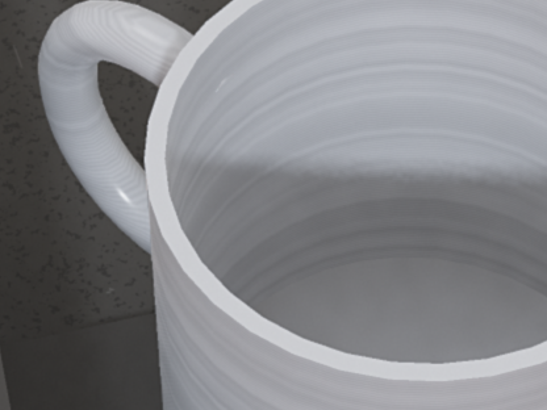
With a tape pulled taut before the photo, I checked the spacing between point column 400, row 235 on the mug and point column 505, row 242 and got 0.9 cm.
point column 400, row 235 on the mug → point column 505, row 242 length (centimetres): 0.9
